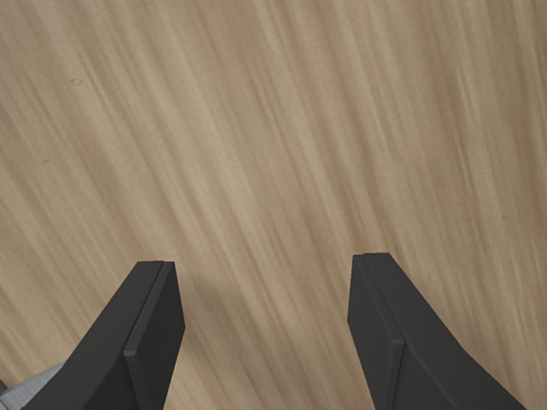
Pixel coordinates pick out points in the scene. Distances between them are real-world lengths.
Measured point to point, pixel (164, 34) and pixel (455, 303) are 0.09 meters apart.
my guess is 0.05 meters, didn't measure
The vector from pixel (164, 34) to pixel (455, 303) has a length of 0.09 meters.
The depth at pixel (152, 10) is 0.07 meters.
